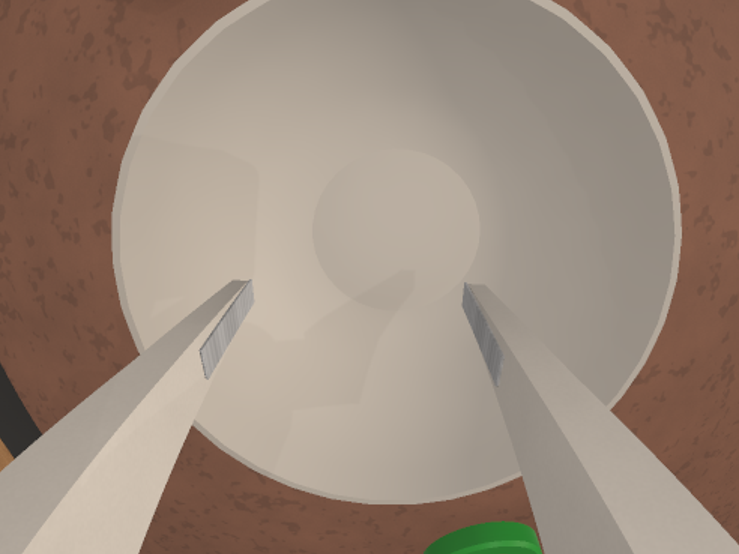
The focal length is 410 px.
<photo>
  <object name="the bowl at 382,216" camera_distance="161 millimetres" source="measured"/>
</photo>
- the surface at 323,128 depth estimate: 143 millimetres
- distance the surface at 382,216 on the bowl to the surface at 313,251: 32 millimetres
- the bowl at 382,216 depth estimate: 161 millimetres
